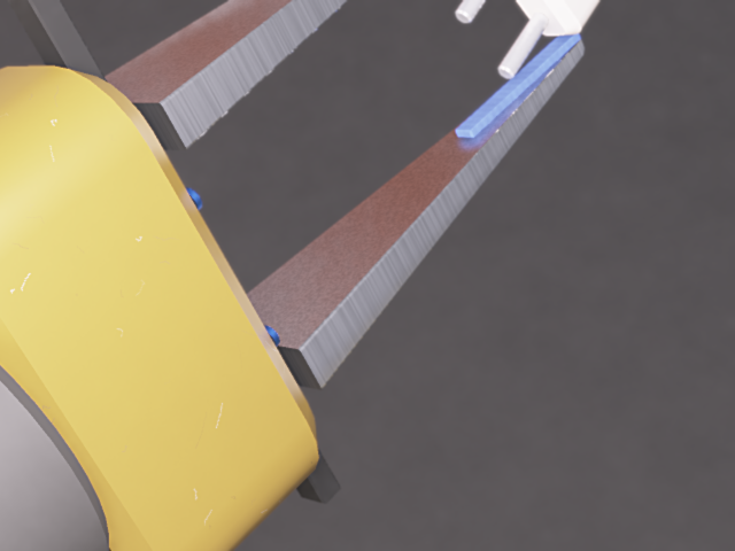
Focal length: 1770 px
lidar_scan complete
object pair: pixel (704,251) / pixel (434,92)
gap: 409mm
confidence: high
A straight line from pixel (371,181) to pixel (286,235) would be 127mm long.
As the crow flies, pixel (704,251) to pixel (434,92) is 409mm.
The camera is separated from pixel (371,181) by 2129mm.
